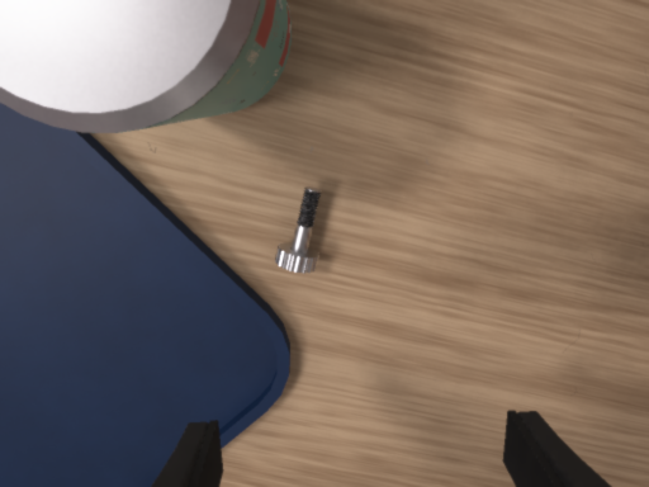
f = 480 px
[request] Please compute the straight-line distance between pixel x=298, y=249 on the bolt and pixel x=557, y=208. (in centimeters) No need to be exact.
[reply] about 12 cm
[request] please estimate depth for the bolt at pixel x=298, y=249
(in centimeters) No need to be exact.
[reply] about 21 cm
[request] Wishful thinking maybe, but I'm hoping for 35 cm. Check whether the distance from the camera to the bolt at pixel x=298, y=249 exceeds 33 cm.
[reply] no
